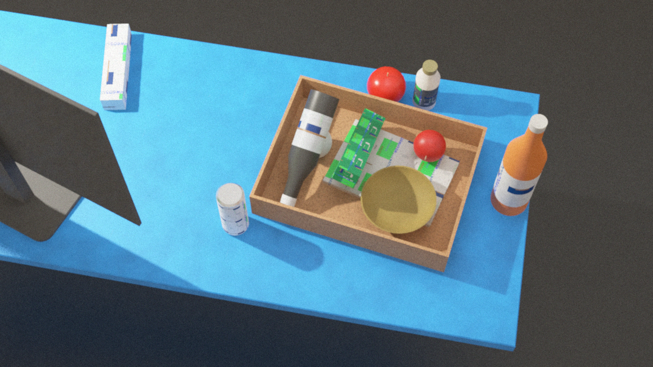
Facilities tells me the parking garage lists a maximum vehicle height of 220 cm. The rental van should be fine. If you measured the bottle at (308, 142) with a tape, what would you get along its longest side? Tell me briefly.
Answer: The longest visible dimension of the bottle at (308, 142) is 23 cm.
